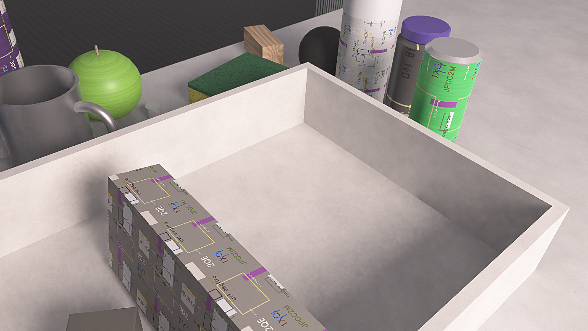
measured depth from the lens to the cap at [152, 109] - 55.8 cm.
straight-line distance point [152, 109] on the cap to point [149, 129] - 13.8 cm.
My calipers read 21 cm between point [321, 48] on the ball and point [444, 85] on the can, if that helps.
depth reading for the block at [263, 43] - 66.2 cm.
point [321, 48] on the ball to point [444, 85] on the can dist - 21 cm.
